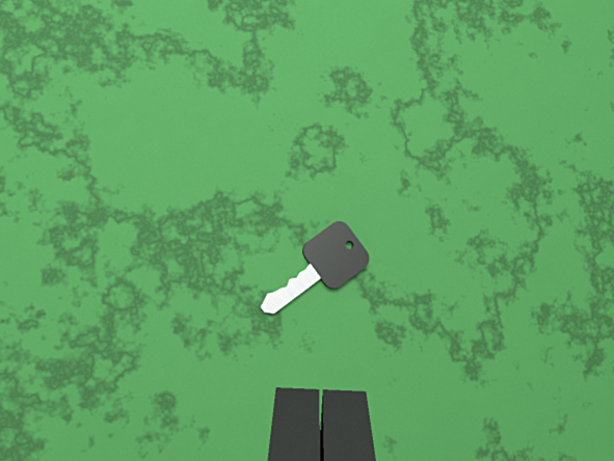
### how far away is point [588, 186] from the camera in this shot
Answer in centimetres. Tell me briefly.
I'd say 30.6 cm.

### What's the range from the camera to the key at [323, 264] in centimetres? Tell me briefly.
Maybe 27 cm.

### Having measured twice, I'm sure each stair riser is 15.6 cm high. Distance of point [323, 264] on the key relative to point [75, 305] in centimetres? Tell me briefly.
Roughly 11 cm in a straight line.

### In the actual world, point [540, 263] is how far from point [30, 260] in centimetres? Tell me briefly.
About 24 cm, straight-line.

